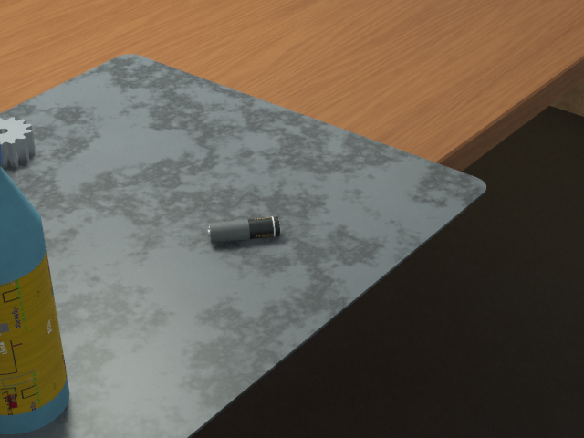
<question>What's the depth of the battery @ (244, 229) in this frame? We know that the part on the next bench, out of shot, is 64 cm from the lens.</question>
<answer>82.2 cm</answer>
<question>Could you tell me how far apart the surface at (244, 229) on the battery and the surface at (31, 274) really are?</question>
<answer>22.8 cm</answer>
